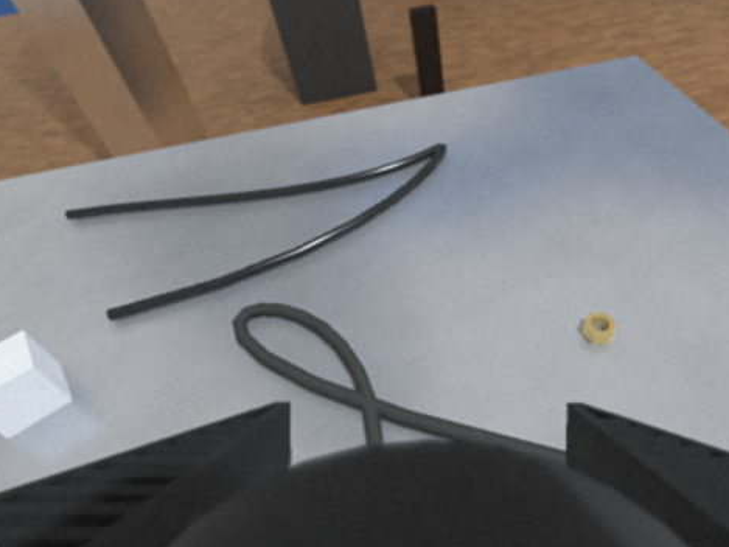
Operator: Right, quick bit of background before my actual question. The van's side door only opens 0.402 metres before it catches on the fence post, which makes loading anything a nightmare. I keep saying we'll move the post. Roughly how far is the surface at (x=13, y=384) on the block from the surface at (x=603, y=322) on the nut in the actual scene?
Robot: My estimate is 0.266 metres.
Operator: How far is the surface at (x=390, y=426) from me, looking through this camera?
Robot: About 0.216 metres.
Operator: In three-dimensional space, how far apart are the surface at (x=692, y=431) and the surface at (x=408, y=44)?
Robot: About 2.585 metres apart.
